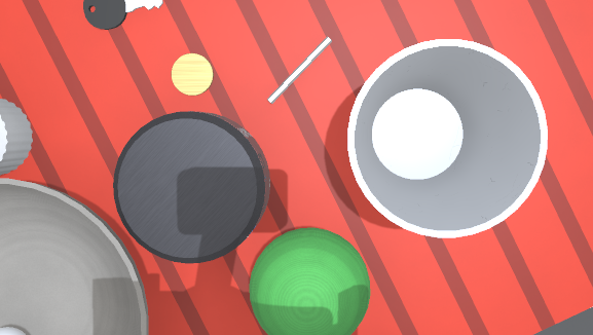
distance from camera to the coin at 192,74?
About 37.5 cm

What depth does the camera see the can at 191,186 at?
About 34.6 cm

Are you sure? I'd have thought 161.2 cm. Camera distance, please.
About 34.6 cm

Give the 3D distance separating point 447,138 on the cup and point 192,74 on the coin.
About 15.6 cm

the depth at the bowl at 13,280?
About 39 cm

